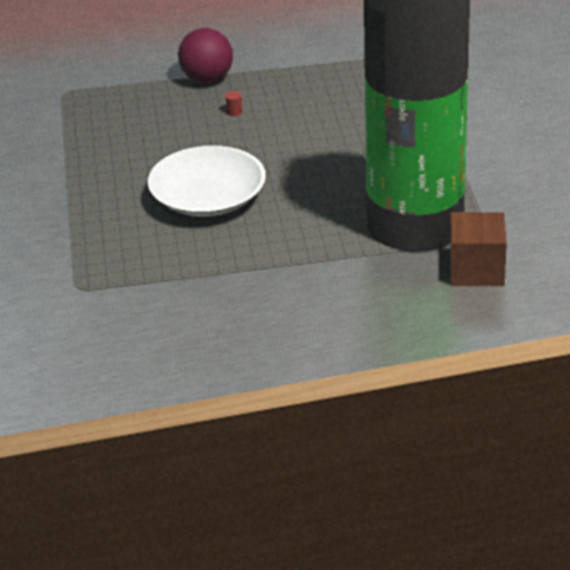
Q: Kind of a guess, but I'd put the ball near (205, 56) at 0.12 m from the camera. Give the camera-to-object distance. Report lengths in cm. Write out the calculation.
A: Actual size ~ 5.5 cm
Edge pixels: (178, 55), (232, 55)
Apparent size = 232 - 178 = 54 px
Focal length ~ 1590 px
Distance = focal length * actual size / apparent size = 1590 * 5.5 / 54 = 161.9 cm
